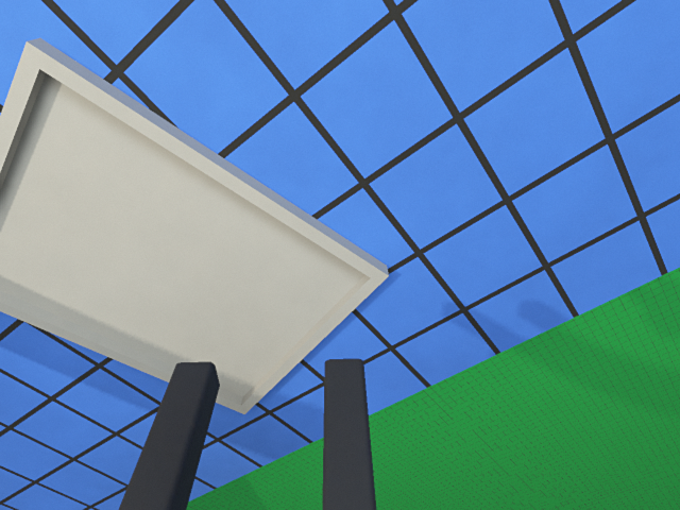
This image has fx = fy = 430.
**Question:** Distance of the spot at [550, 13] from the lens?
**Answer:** Its depth is about 189 millimetres.

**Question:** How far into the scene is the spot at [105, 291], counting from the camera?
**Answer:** It's 265 millimetres away.

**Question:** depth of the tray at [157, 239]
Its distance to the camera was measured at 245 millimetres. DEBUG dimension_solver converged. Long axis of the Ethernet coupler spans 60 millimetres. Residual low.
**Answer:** That's 245 millimetres.

